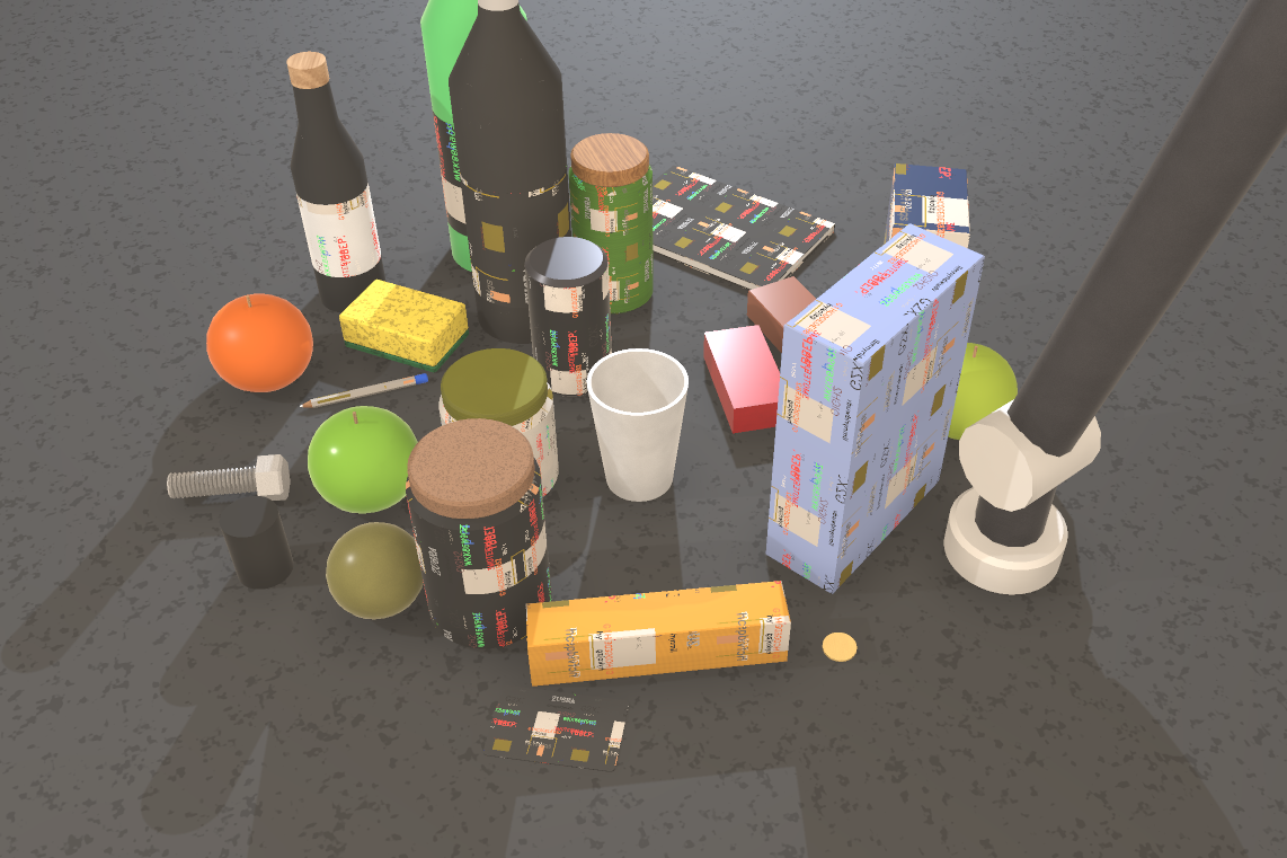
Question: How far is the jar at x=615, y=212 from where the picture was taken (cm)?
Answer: 107.8 centimeters.

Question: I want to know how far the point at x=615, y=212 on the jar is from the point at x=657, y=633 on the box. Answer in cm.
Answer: 39.6 centimeters.

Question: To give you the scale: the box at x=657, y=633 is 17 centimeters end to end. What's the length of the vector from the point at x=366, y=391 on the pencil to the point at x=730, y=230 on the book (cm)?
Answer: 38.1 centimeters.

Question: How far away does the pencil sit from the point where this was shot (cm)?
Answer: 104.2 centimeters.

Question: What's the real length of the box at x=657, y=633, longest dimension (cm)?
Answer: 17 centimeters.

